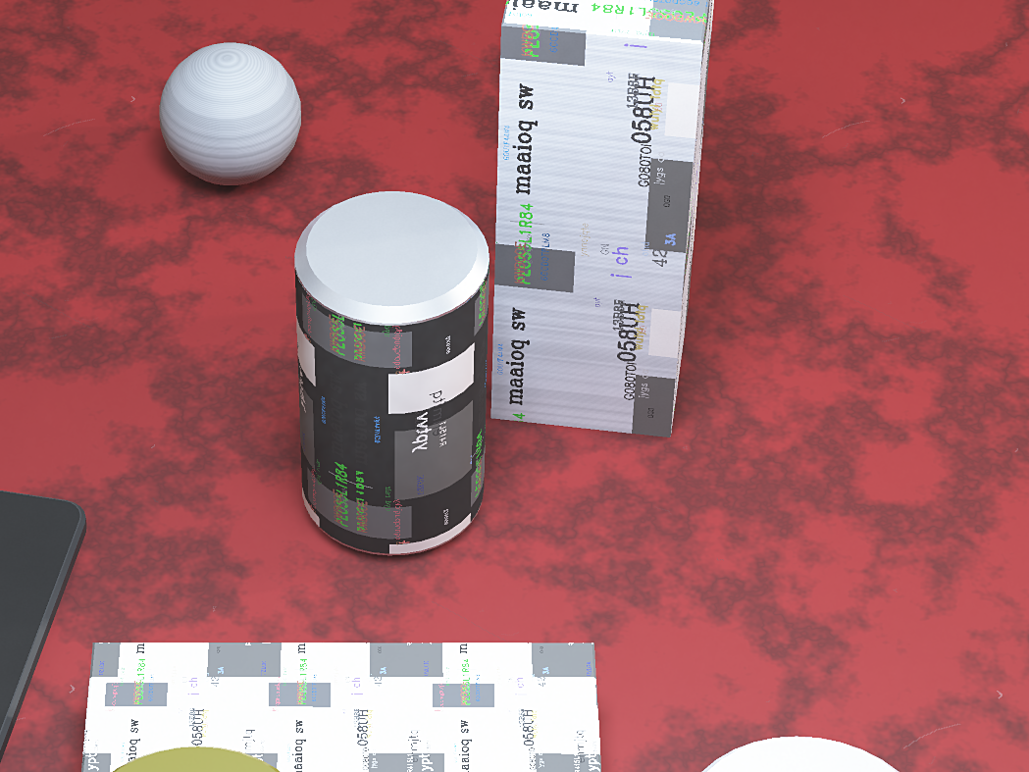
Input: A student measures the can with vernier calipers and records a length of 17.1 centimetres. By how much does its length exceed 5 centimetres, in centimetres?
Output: 12.1 centimetres.
